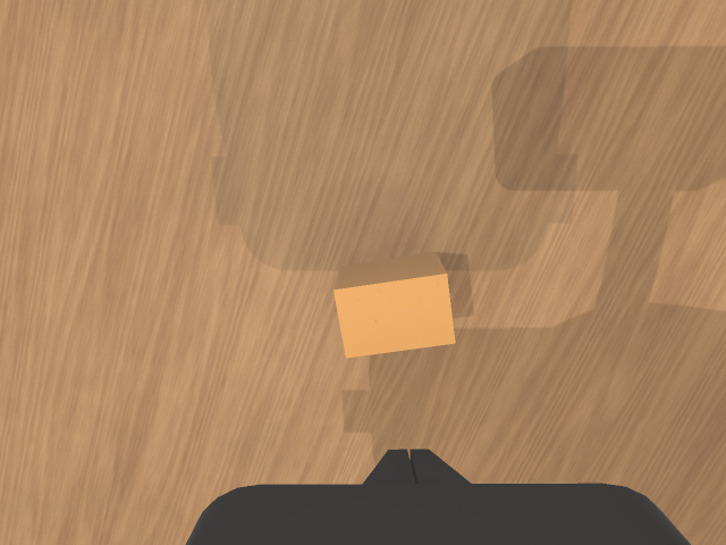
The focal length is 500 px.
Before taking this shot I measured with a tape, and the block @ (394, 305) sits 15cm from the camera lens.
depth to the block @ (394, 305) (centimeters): 15
